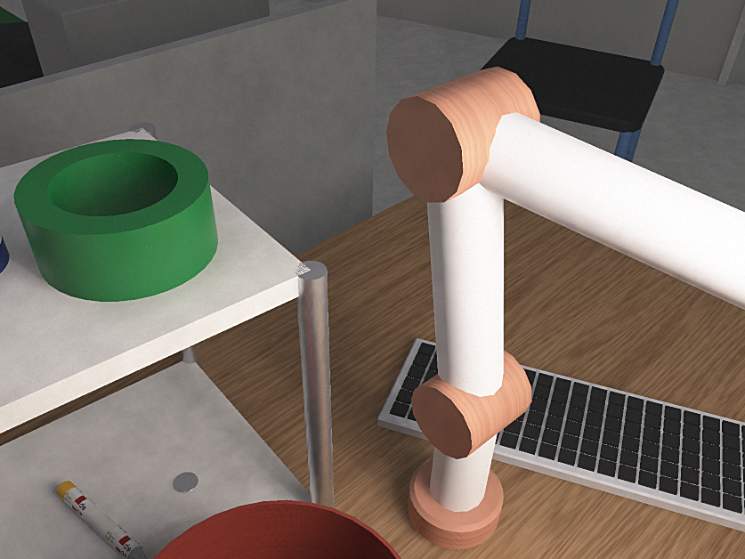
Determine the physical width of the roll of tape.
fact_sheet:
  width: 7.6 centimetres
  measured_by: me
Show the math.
True span = 7.6 cm (given)
So the width is 7.6 cm.
